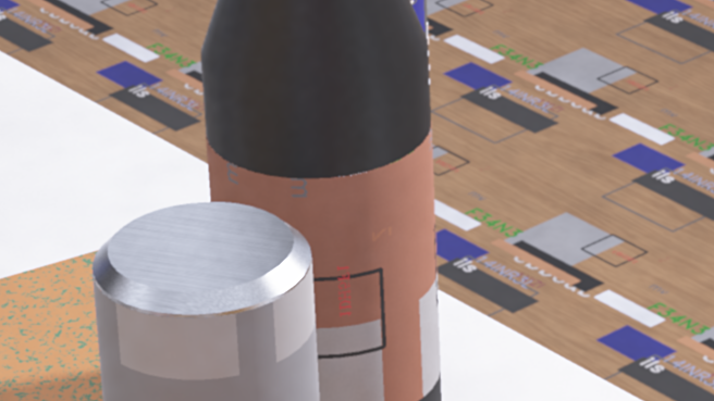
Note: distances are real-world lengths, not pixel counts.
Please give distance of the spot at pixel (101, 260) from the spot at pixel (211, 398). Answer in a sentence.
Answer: Going straight from the spot at pixel (101, 260) to the spot at pixel (211, 398) covers 4.3 cm.
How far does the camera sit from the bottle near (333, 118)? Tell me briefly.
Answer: The depth at the bottle near (333, 118) is 101.6 cm.
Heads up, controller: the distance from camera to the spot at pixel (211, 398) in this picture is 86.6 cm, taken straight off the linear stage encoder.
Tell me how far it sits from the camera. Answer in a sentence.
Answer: The z-distance from the camera to the spot at pixel (211, 398) is 86.6 cm.
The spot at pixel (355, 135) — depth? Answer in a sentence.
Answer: The spot at pixel (355, 135) has a depth from the camera of 93.6 cm.
